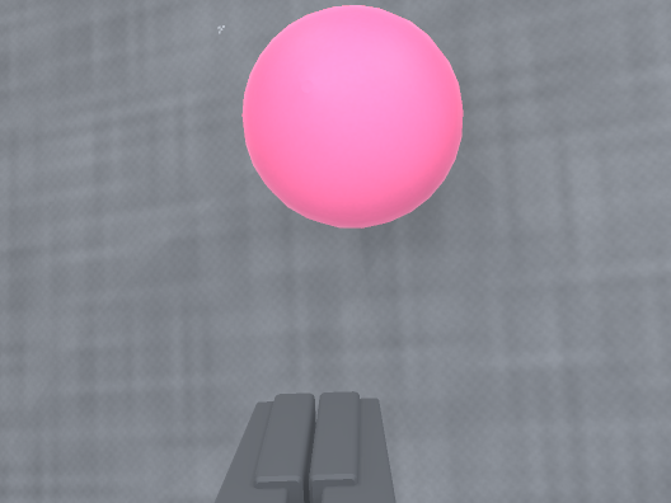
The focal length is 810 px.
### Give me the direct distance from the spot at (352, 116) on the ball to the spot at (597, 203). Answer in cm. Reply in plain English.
The spot at (352, 116) on the ball and the spot at (597, 203) are 5.6 cm apart.

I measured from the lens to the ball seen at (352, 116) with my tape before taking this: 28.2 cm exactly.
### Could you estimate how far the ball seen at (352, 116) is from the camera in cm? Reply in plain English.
Relative to the camera, the ball seen at (352, 116) sits at a depth of 28.2 cm.

